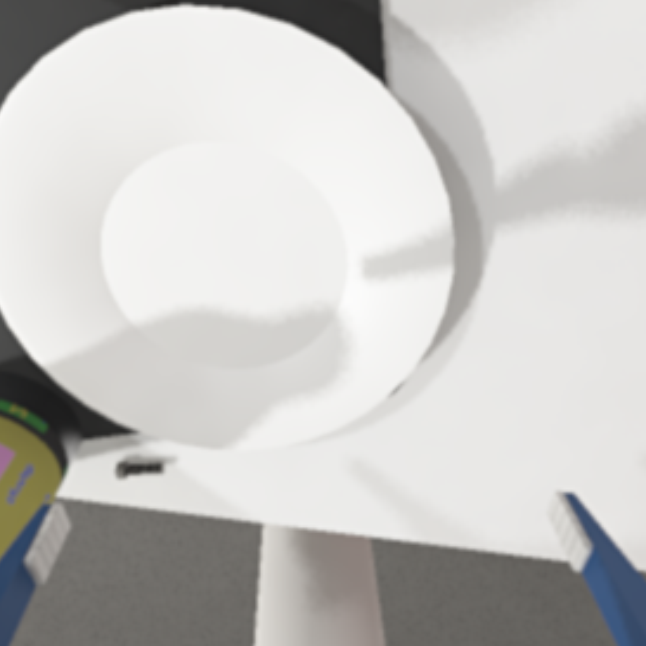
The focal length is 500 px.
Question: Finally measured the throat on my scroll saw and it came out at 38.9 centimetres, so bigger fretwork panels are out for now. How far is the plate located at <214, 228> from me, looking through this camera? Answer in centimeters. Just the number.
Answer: 15.6

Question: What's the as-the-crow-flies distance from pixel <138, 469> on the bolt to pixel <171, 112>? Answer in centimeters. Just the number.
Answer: 14.4

